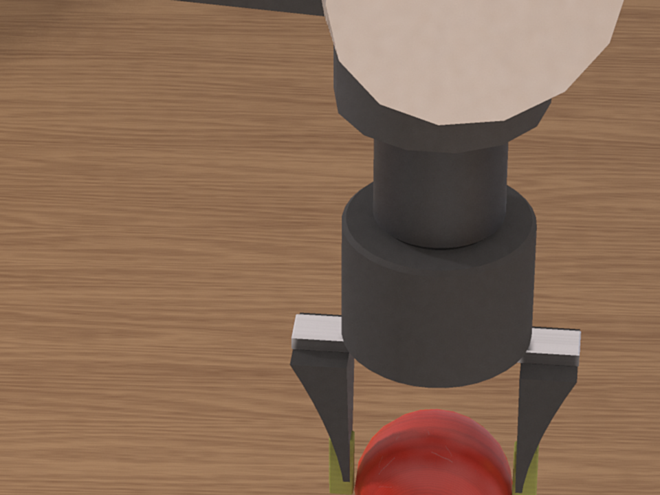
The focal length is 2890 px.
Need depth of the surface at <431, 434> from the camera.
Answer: ~1099 mm.
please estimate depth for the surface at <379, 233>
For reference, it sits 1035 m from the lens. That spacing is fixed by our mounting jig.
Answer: About 1035 mm, going by the photo. Is 1035 m a typo?
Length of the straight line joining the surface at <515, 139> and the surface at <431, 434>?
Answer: ~2385 mm.
